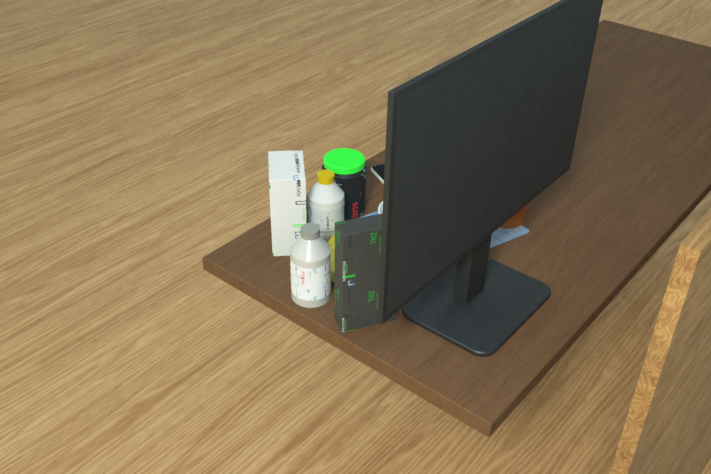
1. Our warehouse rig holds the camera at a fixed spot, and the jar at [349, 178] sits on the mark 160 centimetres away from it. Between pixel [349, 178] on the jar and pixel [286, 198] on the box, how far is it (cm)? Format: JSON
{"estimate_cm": 17}
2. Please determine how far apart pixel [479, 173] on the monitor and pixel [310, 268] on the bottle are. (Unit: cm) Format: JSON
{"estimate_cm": 34}
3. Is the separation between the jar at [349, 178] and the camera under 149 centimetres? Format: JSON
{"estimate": false}
